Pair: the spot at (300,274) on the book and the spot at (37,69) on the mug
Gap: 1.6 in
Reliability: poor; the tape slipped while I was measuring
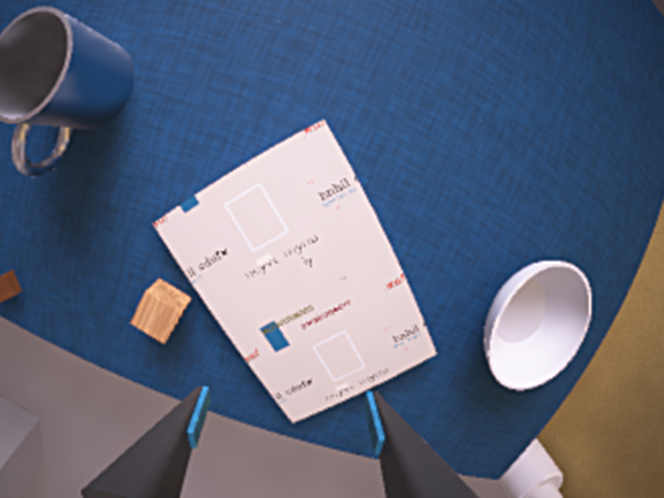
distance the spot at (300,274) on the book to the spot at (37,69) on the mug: 10.1 in
